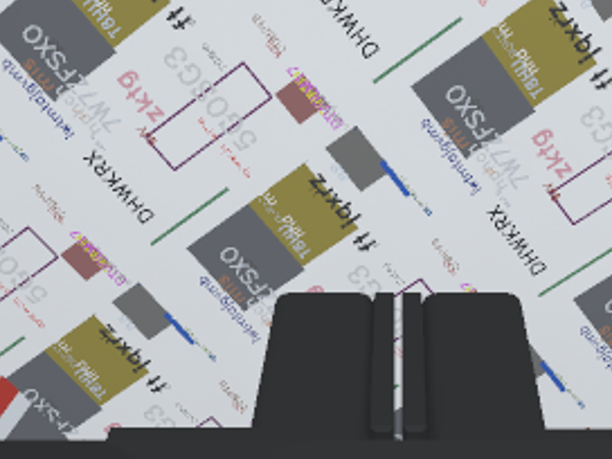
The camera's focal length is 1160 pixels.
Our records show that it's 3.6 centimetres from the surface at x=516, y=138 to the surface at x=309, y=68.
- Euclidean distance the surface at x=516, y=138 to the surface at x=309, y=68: 3.6 centimetres
